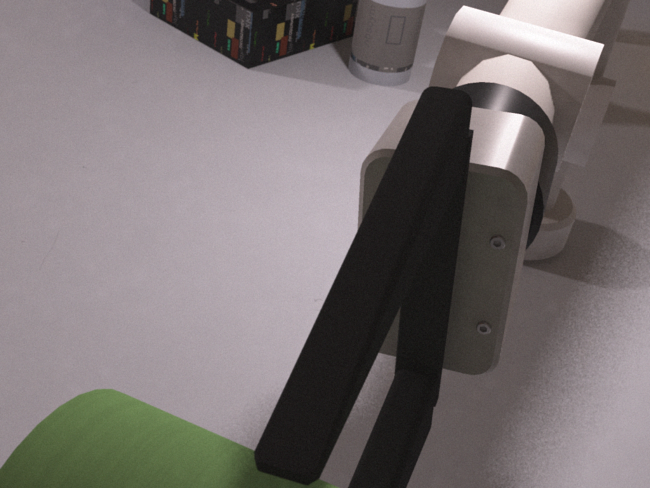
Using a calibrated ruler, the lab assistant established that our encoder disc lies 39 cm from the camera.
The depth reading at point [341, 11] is 89 cm.
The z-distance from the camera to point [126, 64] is 79 cm.
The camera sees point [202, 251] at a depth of 58 cm.
